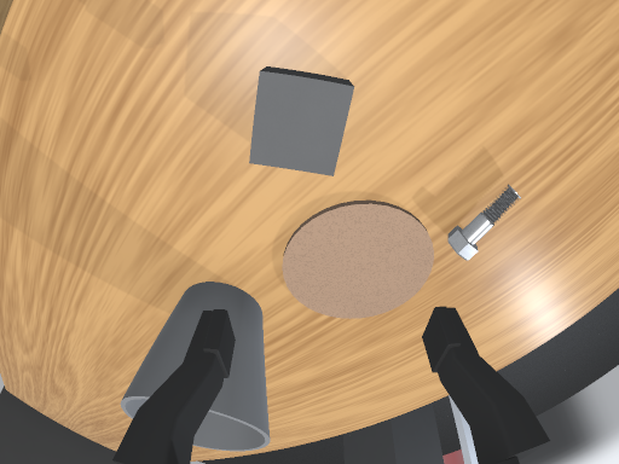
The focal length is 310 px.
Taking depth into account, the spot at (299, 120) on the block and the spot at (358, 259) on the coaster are 9.7 cm apart.
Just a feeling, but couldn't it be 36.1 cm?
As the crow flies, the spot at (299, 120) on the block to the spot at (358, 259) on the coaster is 9.7 cm.
